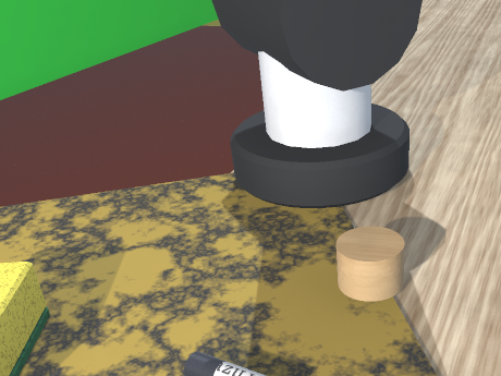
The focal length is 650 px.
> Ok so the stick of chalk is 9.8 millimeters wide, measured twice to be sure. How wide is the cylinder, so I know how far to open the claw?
roughly 36 millimeters
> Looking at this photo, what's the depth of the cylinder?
roughly 346 millimeters
